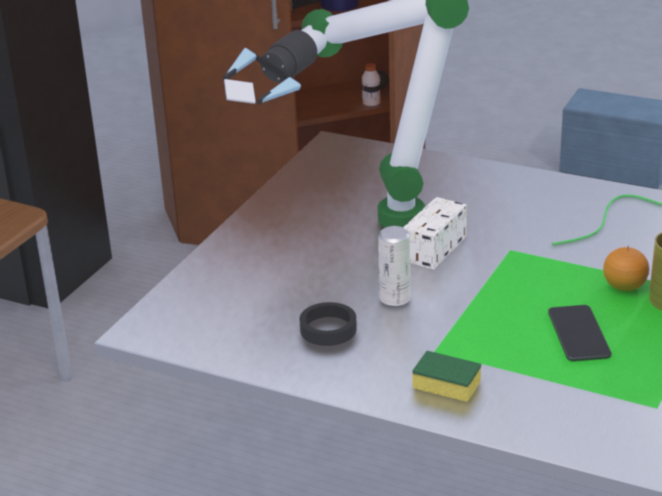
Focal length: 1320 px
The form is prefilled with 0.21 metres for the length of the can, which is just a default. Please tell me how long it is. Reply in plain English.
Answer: The longest visible dimension of the can is 0.14 metres.
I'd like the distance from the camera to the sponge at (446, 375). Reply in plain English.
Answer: The distance between the lens and the sponge at (446, 375) is 2.04 metres.
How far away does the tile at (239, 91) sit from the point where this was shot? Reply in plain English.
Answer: The depth at the tile at (239, 91) is 2.34 metres.
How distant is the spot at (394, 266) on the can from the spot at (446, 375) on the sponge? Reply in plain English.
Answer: Measured in 3D, the distance from the spot at (446, 375) on the sponge to the spot at (394, 266) on the can is 0.26 metres.
